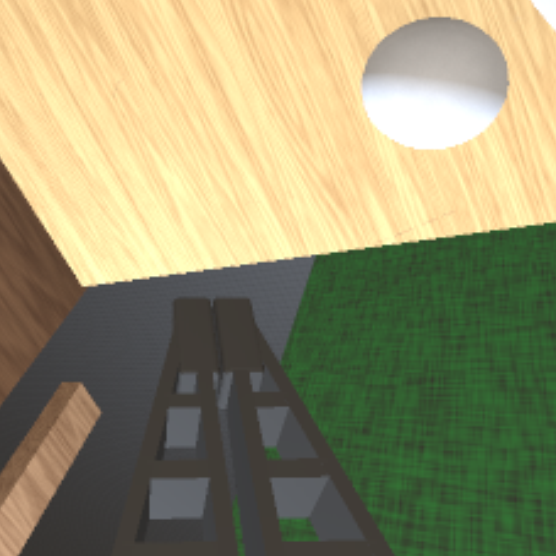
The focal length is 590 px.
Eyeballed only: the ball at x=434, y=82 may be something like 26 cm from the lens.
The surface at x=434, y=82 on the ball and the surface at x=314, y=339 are 69 cm apart.
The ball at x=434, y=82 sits 29 cm from the camera.
